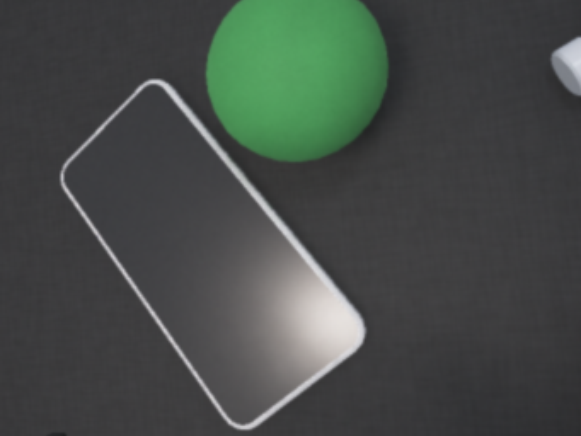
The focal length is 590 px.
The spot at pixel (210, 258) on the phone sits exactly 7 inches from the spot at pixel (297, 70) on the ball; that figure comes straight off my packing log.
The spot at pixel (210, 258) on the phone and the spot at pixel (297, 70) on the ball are 7 inches apart.
